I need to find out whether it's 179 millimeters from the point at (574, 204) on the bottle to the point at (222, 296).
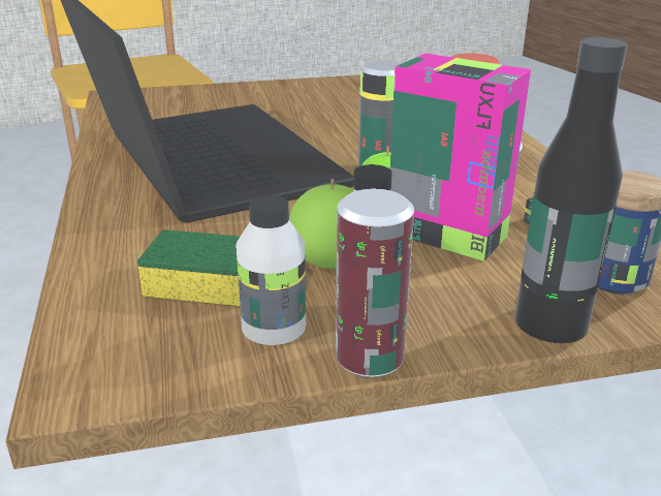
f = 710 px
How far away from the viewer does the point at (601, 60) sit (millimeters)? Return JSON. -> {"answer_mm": 474}
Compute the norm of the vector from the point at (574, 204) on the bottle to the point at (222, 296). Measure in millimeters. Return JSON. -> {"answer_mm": 295}
